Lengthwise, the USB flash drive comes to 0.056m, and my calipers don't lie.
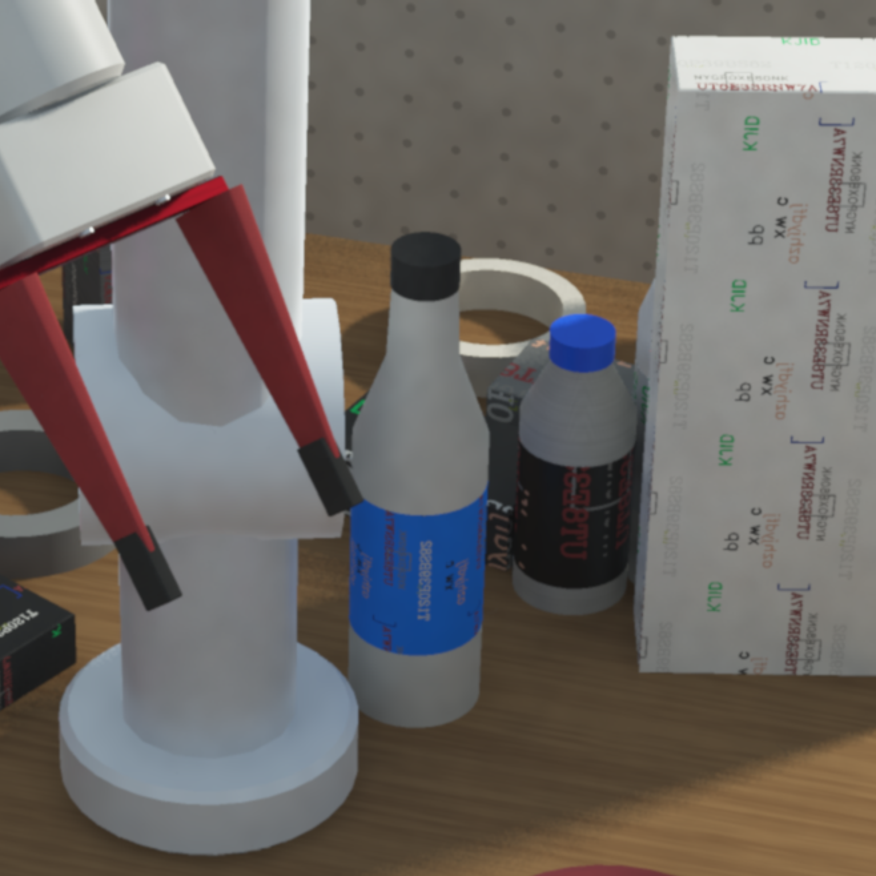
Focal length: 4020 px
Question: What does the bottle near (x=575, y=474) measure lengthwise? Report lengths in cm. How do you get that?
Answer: Distance ≈ 185.8 cm
Edge pixels: (568, 614), (583, 314)
Size in pixels = √((583 - 568)² + (614 - 314)²) = 300 px
True size = distance · size in pixels / focal length = 185.8 · 300 / 4020 = 13.9 cm
